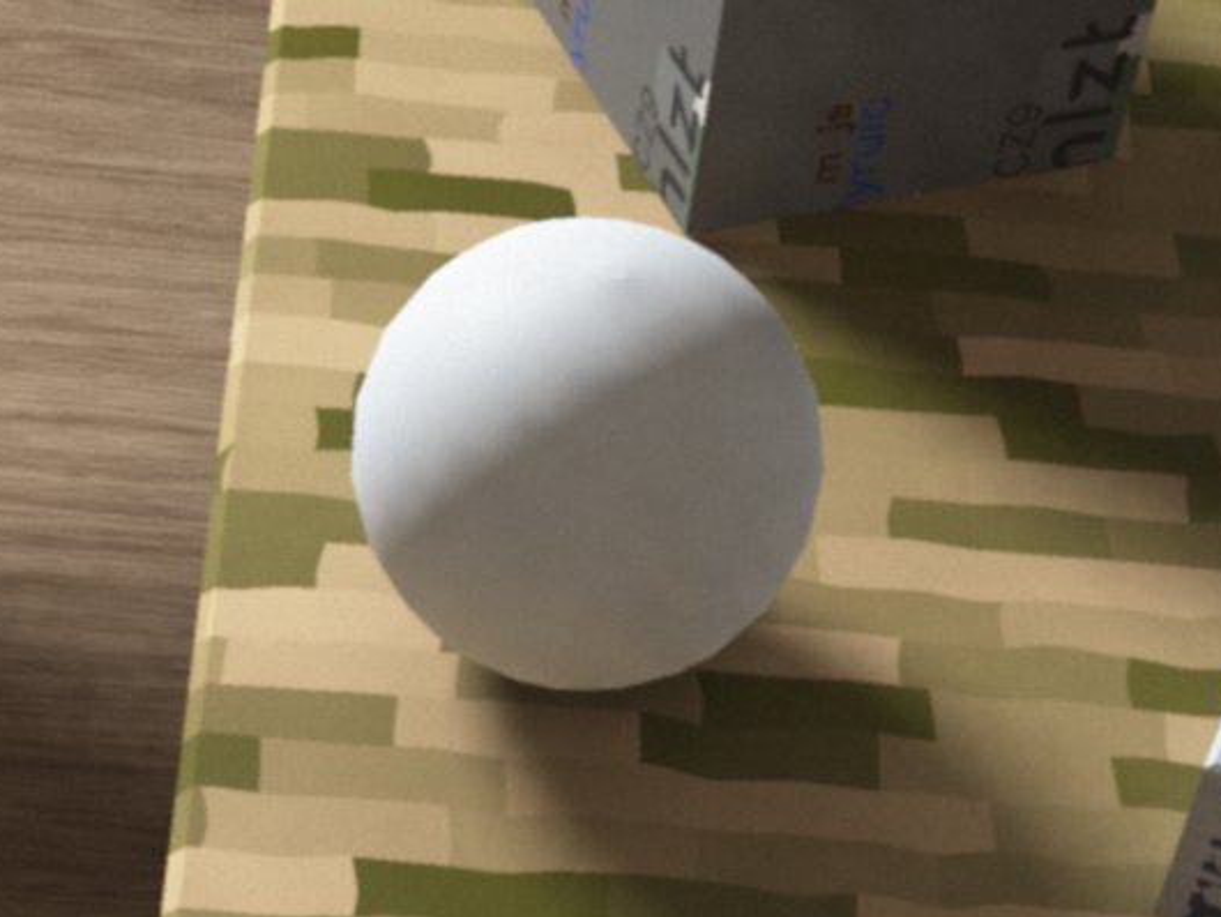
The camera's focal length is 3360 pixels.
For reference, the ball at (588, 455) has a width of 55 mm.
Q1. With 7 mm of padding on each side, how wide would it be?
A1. 69 mm

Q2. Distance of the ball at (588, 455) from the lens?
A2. About 376 mm

